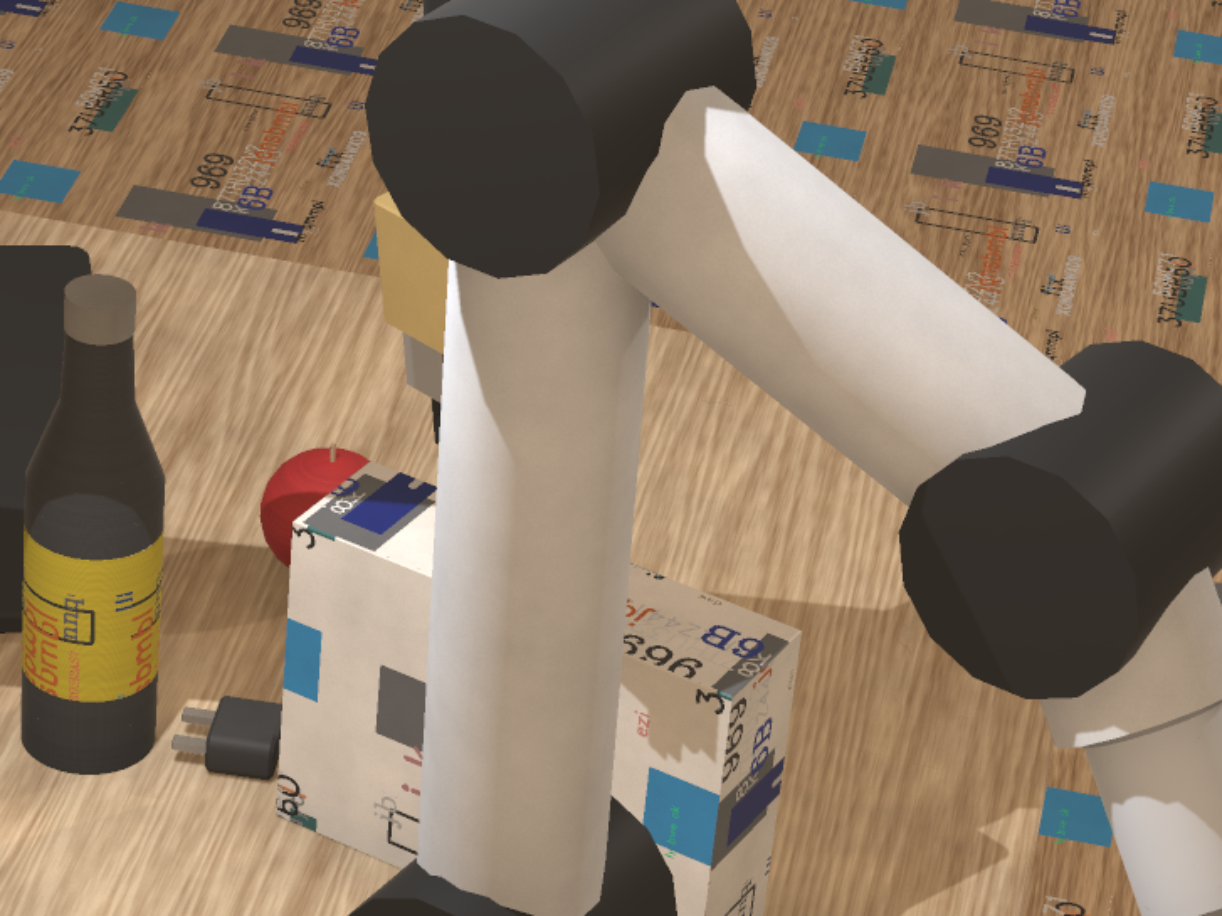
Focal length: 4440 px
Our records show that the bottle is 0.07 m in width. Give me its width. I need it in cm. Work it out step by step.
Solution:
True size = 7.0 cm (given)
So the width is 7.0 cm.
